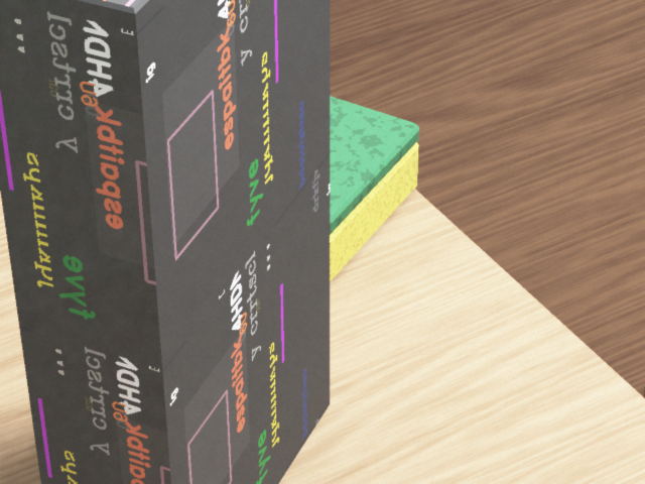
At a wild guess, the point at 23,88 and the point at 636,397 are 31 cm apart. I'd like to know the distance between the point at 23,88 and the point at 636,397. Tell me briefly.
About 23 cm.
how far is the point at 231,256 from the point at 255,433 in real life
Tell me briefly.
Estimated: 6.6 cm.
